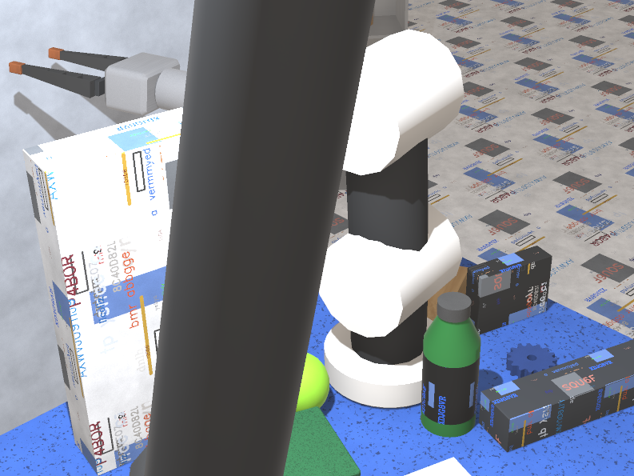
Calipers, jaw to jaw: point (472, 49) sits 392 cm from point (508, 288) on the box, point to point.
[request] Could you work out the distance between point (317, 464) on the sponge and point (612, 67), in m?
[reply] 4.146 m
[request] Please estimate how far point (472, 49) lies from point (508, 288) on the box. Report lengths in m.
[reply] 3.92 m
